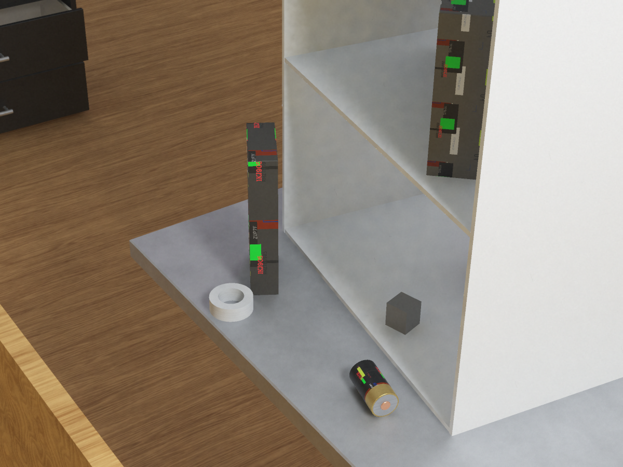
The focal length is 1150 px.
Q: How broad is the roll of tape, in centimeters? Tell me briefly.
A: Maybe 5.3cm.
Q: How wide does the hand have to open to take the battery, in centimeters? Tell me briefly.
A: Around 3.2cm across.
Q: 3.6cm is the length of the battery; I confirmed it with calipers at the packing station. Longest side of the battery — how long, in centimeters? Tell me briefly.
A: 3.6cm end to end.
